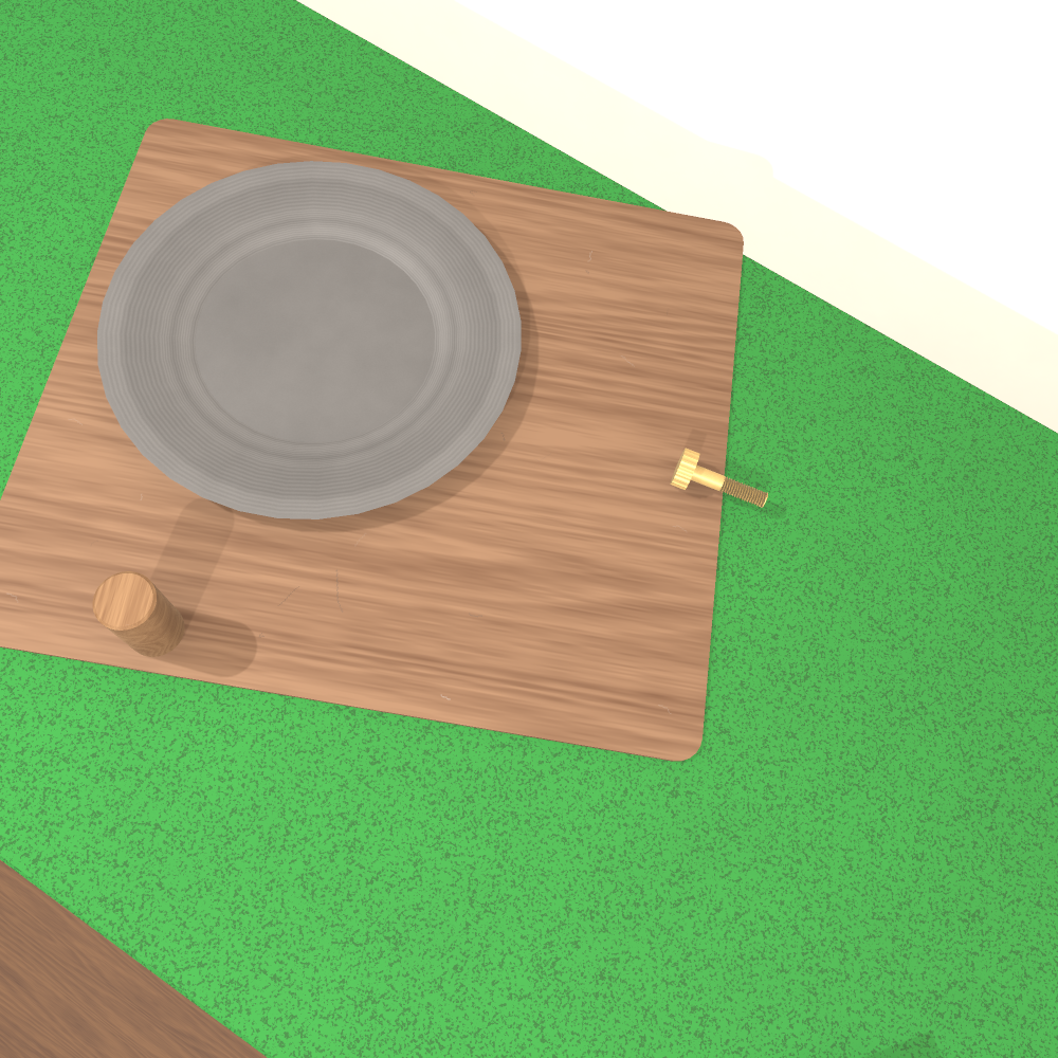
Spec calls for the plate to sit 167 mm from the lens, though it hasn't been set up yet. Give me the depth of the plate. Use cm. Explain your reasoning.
True size ≈ 25.3 cm
Edge pixels: (97, 340), (520, 340)
Apparent size = 520 - 97 = 423 px
Focal length ≈ 940 px
Distance from the camera = focal length × true size / apparent size = 940 × 25.3 / 423 = 56.2 cm
